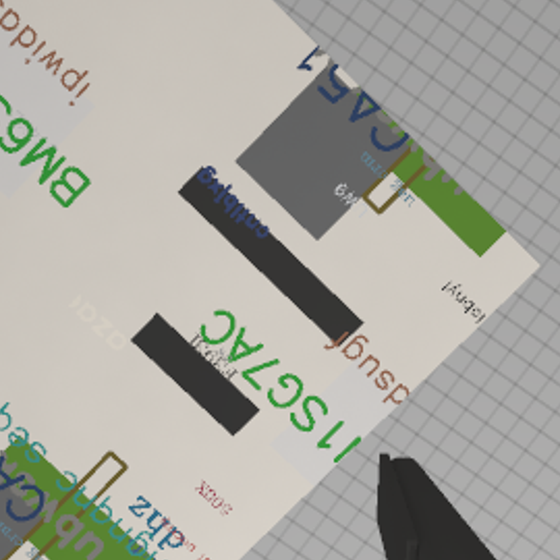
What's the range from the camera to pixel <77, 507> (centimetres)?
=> About 28.5 cm
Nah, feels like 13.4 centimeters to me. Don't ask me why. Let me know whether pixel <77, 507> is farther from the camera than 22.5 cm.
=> Yes
